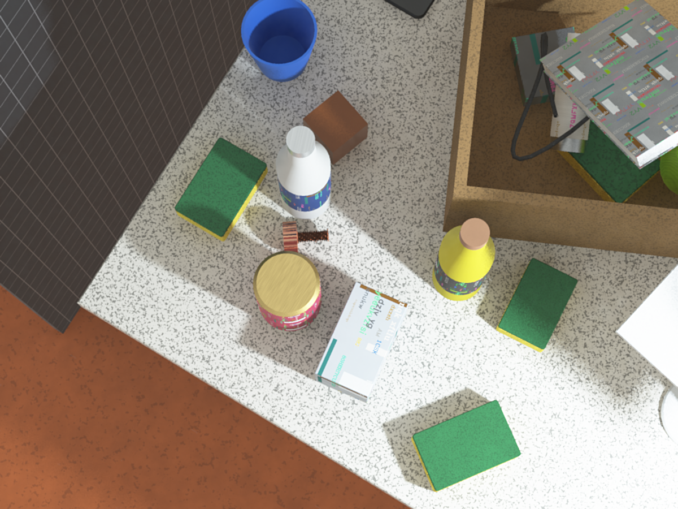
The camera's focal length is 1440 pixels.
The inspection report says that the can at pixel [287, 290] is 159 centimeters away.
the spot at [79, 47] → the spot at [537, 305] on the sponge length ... 72 centimeters.
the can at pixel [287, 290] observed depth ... 159 centimeters.
